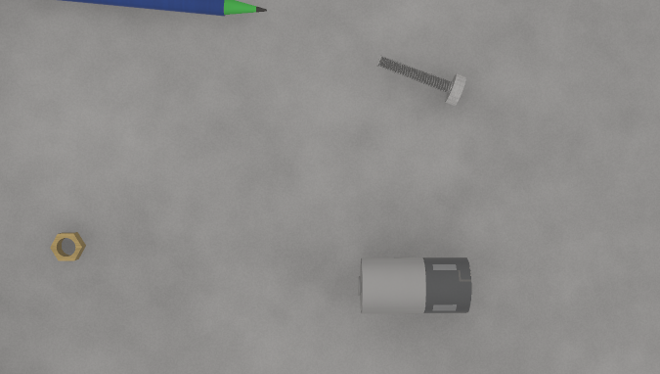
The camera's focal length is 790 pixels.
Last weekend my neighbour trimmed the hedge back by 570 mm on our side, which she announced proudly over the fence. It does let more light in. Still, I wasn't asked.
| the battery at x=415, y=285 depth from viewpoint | 356 mm. |
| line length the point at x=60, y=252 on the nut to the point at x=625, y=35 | 288 mm. |
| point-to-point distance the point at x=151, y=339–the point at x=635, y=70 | 267 mm. |
